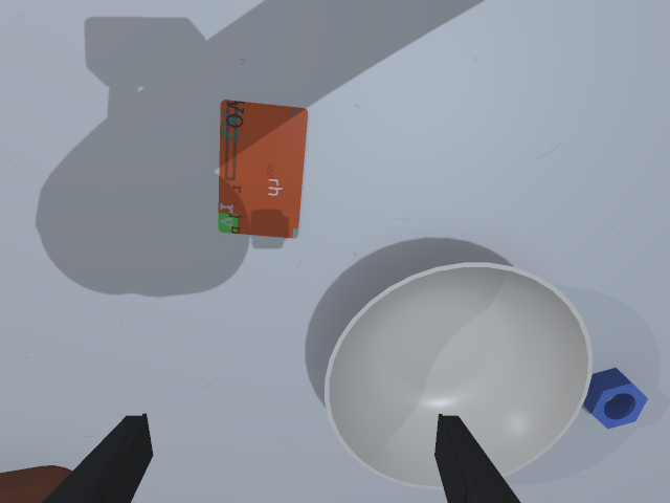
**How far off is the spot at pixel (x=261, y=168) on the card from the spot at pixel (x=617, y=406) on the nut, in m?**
Straight-line distance, the spot at pixel (x=617, y=406) on the nut to the spot at pixel (x=261, y=168) on the card: 0.337 metres.

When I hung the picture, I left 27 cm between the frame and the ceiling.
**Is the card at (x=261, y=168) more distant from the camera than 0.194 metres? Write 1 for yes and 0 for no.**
1

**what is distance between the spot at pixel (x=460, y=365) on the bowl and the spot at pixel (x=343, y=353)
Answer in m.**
Going straight from the spot at pixel (x=460, y=365) on the bowl to the spot at pixel (x=343, y=353) covers 0.102 metres.

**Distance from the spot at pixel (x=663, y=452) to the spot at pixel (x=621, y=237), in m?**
From the spot at pixel (x=621, y=237) to the spot at pixel (x=663, y=452) it is 0.216 metres.

